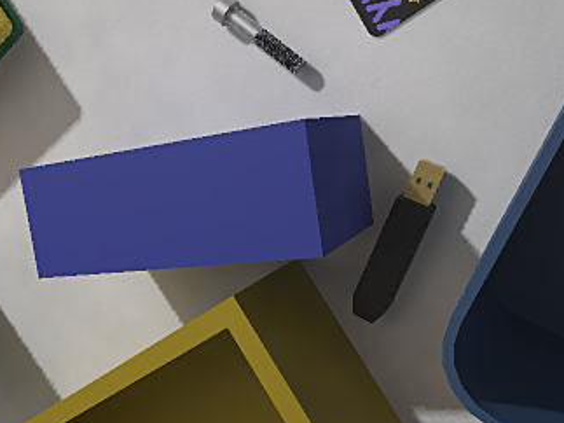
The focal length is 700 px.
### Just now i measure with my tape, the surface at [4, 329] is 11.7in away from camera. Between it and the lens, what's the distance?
11.7in

